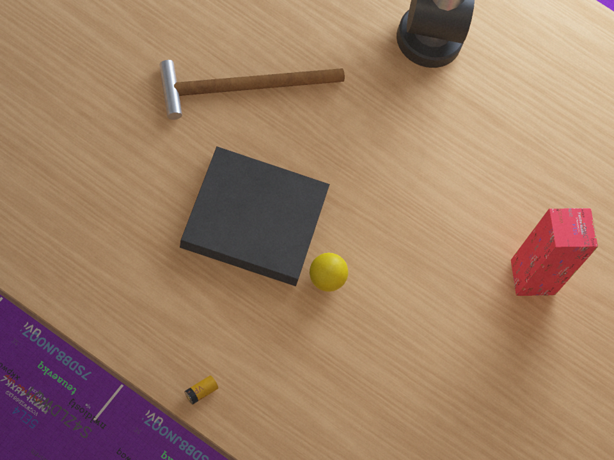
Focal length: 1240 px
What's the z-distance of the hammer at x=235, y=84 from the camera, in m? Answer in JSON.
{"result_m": 2.27}

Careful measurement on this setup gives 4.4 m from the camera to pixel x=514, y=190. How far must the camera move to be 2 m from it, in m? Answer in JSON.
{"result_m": 2.4}

